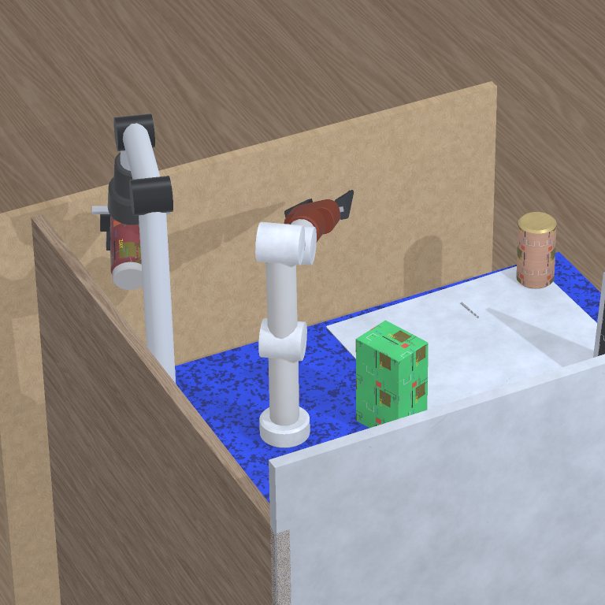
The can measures 0.06 meters across.
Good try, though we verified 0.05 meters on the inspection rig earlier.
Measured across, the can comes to 0.05 meters.
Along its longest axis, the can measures 0.11 meters.
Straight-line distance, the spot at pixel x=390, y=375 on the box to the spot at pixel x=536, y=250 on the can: 0.39 meters.
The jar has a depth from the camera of 3.88 meters.
